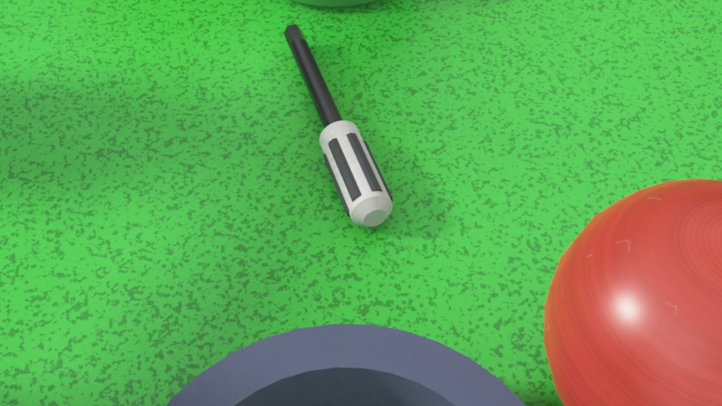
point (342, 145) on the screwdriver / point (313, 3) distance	9.2 cm
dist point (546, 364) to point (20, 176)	18 cm
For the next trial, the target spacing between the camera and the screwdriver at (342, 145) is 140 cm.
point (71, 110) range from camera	28.8 cm
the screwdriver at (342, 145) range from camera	25.4 cm
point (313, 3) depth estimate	32 cm
